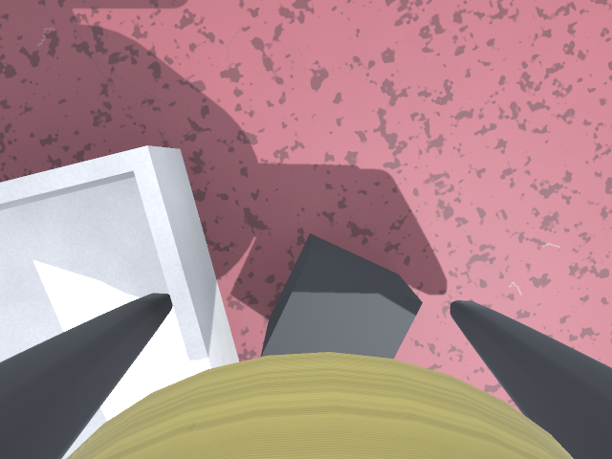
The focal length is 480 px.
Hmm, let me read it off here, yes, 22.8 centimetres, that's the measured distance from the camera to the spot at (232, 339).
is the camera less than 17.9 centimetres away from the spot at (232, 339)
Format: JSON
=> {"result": false}
